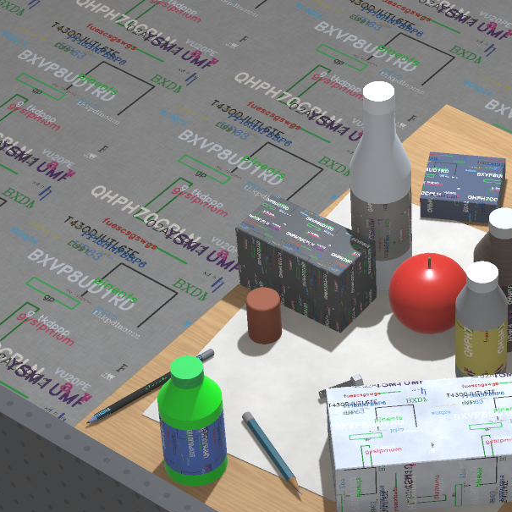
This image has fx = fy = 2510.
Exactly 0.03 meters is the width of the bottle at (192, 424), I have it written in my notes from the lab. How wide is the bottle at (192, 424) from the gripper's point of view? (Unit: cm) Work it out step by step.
Real size = 3.0 cm, as given
Answer: 3.0 cm
